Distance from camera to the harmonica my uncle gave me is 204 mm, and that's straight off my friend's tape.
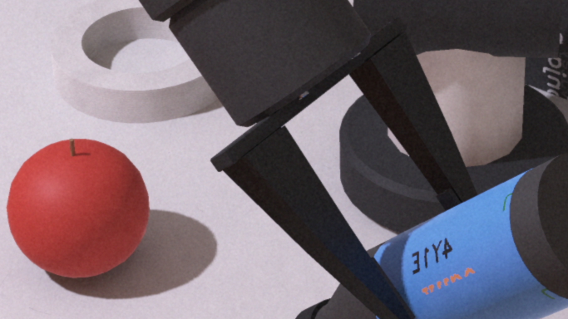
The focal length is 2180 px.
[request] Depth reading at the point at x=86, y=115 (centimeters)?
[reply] About 133.4 cm.
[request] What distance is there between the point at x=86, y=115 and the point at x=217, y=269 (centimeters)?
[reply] About 17.5 cm.
